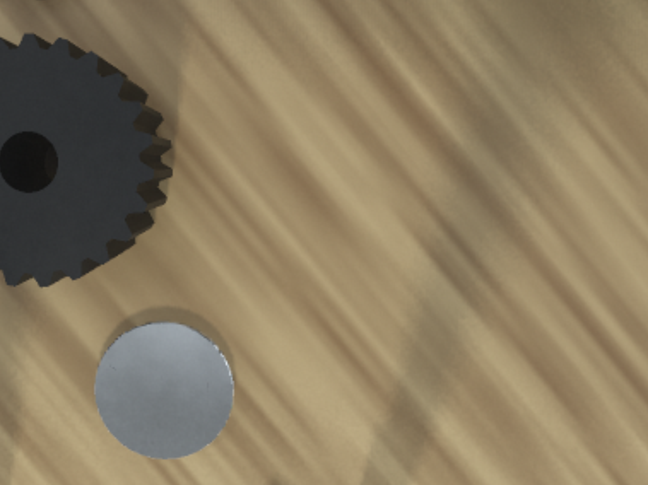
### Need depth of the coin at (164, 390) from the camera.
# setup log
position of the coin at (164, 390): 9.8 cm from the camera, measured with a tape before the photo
9.8 cm

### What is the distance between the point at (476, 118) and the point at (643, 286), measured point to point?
about 3.1 cm

